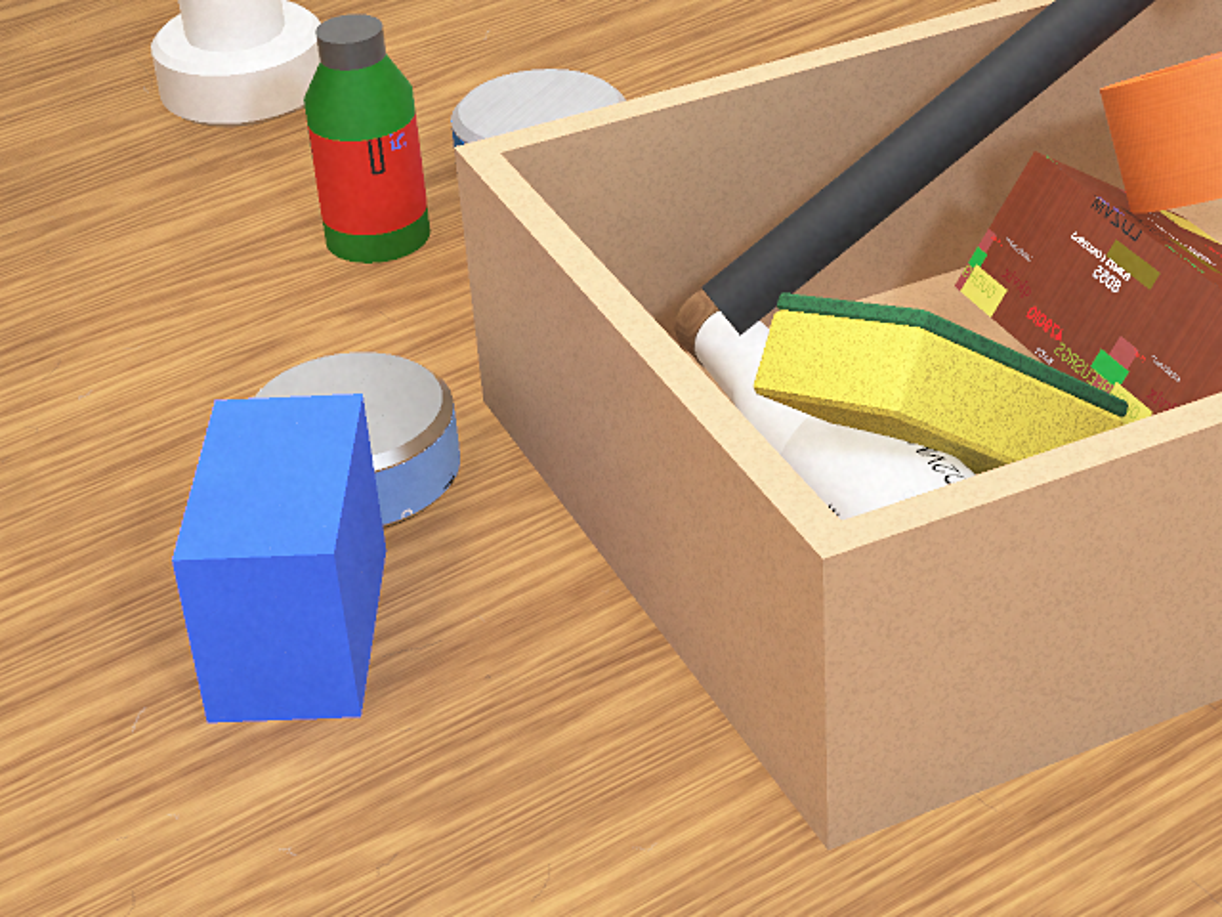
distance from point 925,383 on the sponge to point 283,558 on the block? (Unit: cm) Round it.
22
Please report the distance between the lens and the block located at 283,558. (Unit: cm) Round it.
81
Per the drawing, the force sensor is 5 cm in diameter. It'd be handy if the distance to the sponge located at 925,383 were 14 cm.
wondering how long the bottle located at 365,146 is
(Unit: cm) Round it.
11
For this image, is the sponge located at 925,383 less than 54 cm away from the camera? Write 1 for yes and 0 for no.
0
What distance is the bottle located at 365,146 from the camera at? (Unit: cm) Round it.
107
